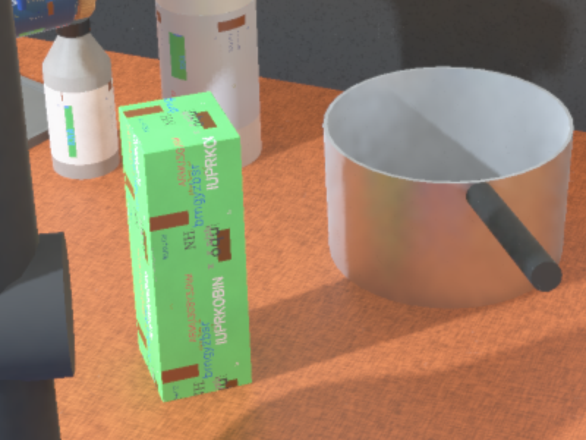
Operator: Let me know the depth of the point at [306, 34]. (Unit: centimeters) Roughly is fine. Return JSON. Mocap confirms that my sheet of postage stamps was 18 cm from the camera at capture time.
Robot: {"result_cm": 181}
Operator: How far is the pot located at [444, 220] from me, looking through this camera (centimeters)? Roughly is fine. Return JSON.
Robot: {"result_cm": 130}
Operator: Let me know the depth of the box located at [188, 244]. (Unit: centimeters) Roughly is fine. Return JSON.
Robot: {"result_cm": 119}
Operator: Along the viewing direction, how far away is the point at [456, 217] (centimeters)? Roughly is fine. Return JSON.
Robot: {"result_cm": 130}
